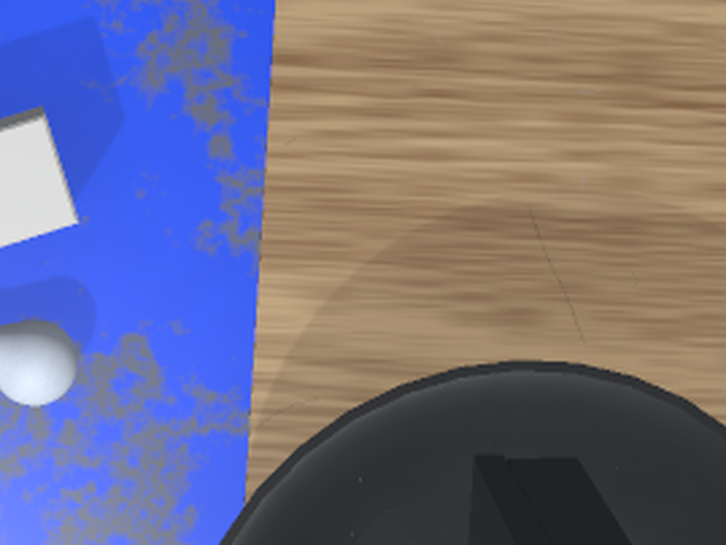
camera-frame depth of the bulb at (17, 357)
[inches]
16

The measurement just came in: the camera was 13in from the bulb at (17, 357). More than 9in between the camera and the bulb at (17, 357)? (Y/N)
Y

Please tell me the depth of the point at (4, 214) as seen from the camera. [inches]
12

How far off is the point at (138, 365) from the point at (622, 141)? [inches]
5

